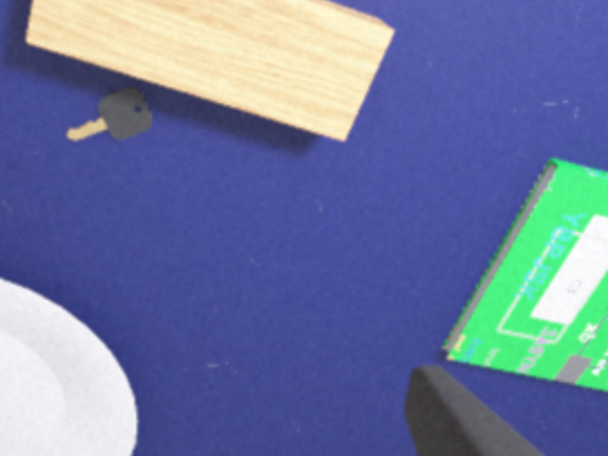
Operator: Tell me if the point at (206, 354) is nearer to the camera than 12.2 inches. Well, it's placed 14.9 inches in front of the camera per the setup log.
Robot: no
